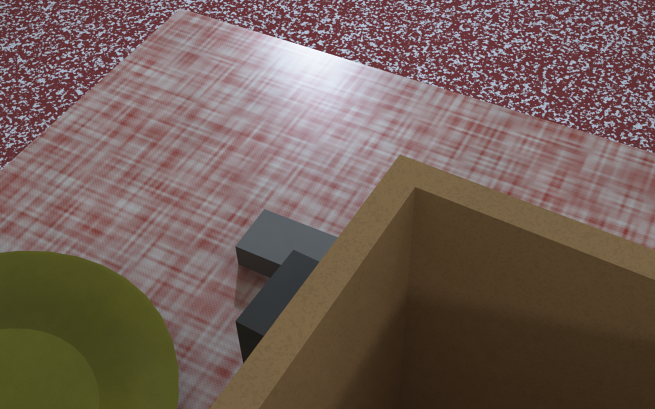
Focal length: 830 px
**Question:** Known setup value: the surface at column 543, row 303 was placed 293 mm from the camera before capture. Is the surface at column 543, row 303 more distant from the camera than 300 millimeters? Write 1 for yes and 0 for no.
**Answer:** 0

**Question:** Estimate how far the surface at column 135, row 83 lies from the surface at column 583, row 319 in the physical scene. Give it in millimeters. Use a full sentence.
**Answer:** Between the surface at column 583, row 319 and the surface at column 135, row 83, the distance is 396 millimeters.

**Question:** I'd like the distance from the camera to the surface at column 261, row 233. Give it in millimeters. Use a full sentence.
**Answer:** The camera is separated from the surface at column 261, row 233 by 468 millimeters.

